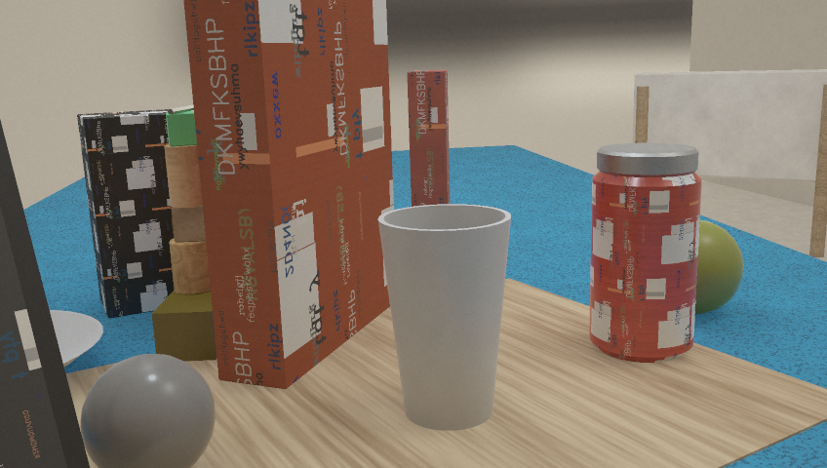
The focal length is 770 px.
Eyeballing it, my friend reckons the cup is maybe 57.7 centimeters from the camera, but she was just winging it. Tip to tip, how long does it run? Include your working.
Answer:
Depth ≈ 44.1 cm
Opposite edges: (444, 204), (444, 430)
Span in pixels = 430 − 204 = 226 px
Physical span = depth × span in pixels ÷ focal length = 44.1 × 226 ÷ 770 = 12.9 cm
